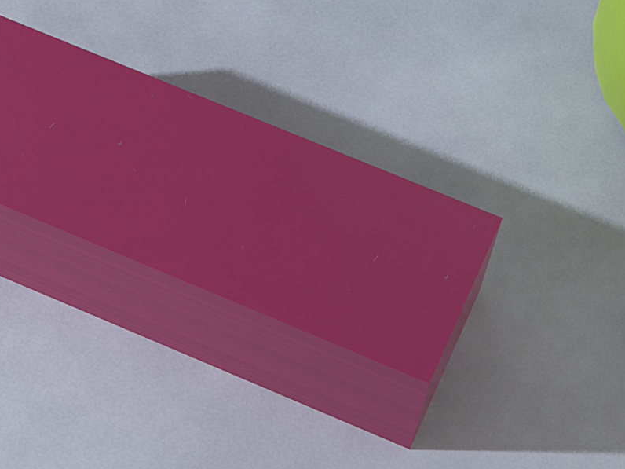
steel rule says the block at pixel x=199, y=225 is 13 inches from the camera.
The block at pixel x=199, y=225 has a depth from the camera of 13 inches.
